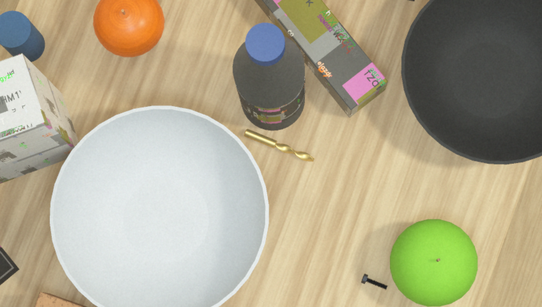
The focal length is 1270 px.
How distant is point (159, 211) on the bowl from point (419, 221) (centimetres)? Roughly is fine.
24

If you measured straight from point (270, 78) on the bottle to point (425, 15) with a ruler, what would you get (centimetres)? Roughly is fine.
20

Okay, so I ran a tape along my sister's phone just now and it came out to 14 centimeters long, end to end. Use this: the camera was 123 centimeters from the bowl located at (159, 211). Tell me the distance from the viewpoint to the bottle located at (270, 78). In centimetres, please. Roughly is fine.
106

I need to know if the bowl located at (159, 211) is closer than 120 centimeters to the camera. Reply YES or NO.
NO

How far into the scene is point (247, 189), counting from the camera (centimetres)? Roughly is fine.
120

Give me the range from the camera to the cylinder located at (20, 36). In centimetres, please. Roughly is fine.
120

